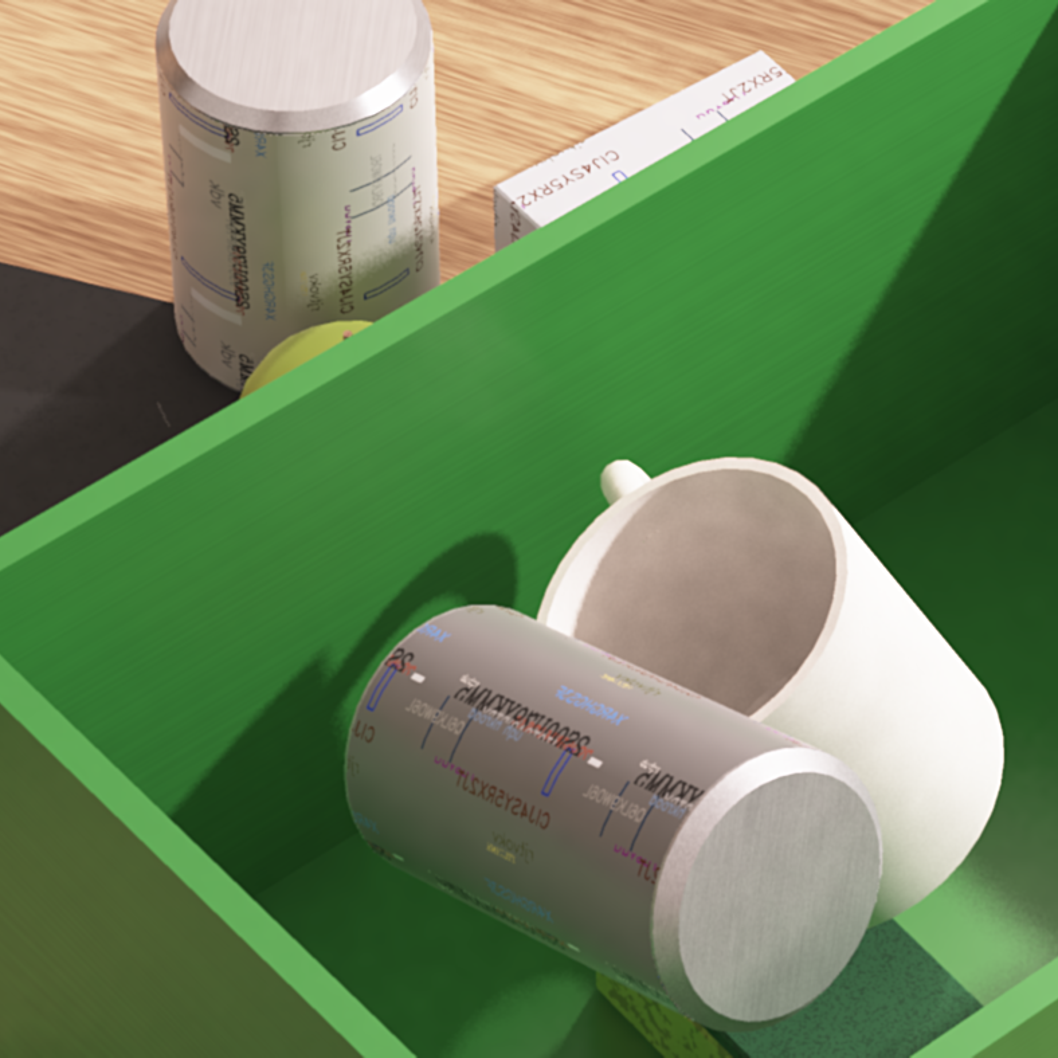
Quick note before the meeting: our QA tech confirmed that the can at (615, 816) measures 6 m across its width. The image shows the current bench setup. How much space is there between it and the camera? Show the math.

6 m can't be right, so I'll go by the picture.
Actual size ≈ 6.5 cm
Endpoints: (548, 944), (677, 685)
Apparent size = √((677 - 548)² + (944 - 685)²) = 289 px
Focal length ≈ 6180 px
Depth = focal length × actual size / apparent size = 6180 × 6.5 / 289 = 139.0 cm
